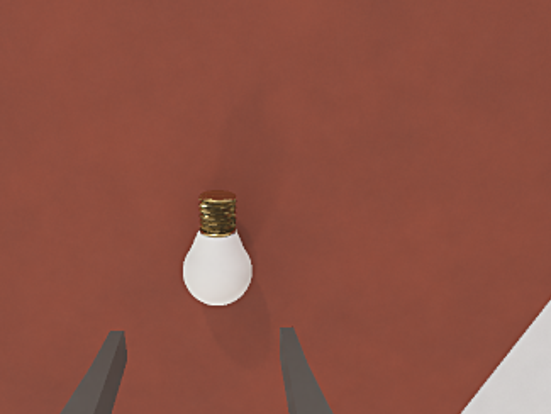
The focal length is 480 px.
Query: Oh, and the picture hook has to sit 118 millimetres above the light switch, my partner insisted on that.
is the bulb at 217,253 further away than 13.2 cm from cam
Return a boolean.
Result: true
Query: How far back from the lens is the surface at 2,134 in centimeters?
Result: 20.4 cm
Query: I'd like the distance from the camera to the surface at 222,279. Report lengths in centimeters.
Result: 20.4 cm
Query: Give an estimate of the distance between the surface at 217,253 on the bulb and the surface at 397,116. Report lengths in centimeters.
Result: 10.2 cm
